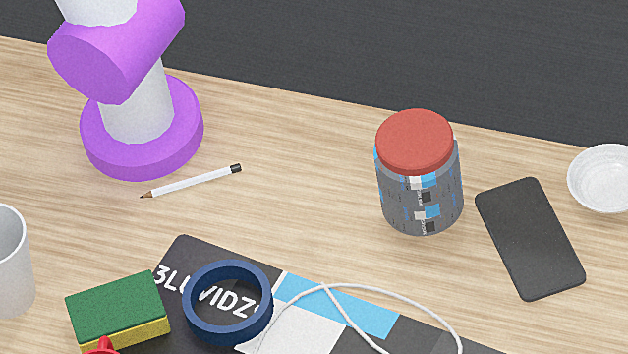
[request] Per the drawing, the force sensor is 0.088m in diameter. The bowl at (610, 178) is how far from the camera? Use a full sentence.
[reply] The range from the camera to the bowl at (610, 178) is 2.5m.
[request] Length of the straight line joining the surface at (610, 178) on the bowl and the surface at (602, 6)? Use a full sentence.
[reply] A string stretched from the surface at (610, 178) on the bowl to the surface at (602, 6) would measure 0.2m.
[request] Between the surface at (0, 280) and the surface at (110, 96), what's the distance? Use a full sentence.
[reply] The 3D distance between the surface at (0, 280) and the surface at (110, 96) comes to 0.2m.
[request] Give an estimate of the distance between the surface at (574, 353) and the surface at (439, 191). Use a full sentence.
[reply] Measured in 3D, the distance from the surface at (574, 353) to the surface at (439, 191) is 0.2m.
